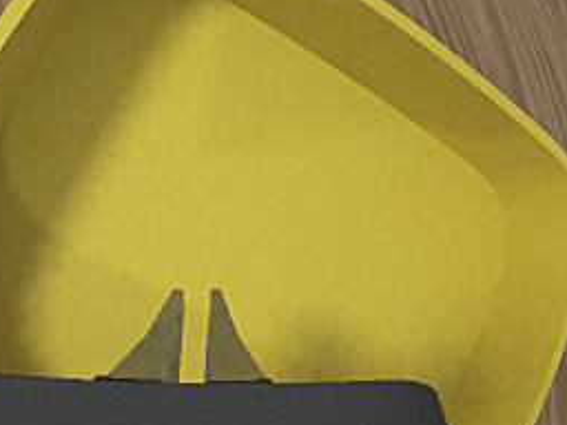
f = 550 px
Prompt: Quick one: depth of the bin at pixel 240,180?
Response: 26.6 cm

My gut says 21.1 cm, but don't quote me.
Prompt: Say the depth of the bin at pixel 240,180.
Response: 26.6 cm

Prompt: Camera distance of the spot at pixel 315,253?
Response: 27.8 cm

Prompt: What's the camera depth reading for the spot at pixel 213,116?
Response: 26.4 cm

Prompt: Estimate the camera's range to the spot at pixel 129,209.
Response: 24.5 cm

